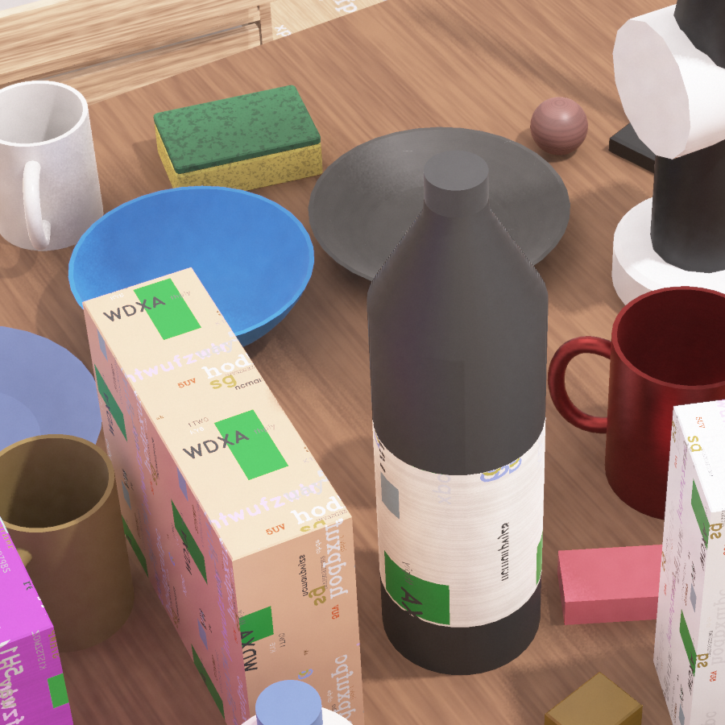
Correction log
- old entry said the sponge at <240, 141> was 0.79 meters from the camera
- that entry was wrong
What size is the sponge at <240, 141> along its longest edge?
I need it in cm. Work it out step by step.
Depth: about 150.2 cm
Opposite edges: (162, 160), (316, 128)
Span in the image = sqrt((316 - 162)^2 + (160 - 128)^2) = 157 px
Focal length: about 2220 px
Actual span = depth * span in the image / focal length = 150.2 * 157 / 2220 = 10.6 cm
